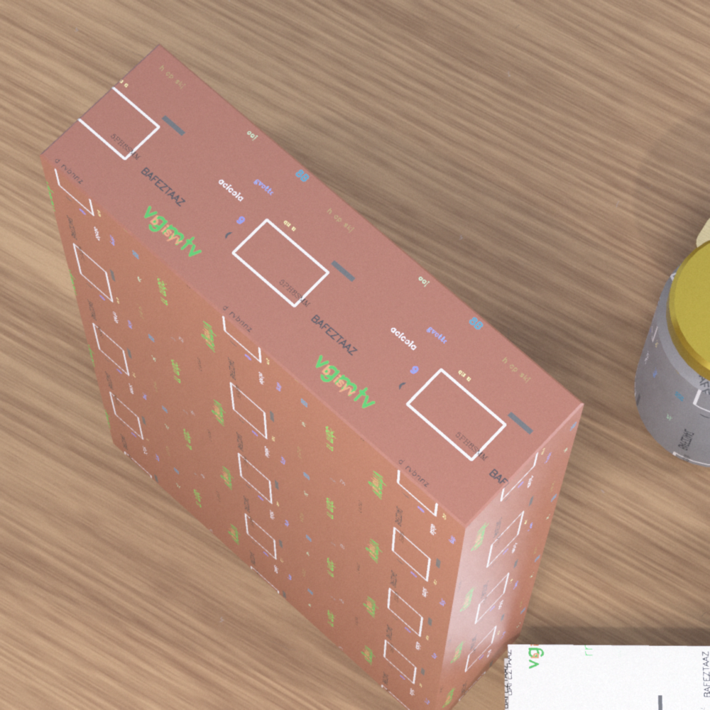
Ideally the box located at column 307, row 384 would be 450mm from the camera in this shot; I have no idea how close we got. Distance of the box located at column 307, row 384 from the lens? About 837mm from the camera.
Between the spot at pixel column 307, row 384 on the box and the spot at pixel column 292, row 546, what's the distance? Approximately 212mm.
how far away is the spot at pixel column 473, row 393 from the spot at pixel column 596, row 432 Around 335mm.
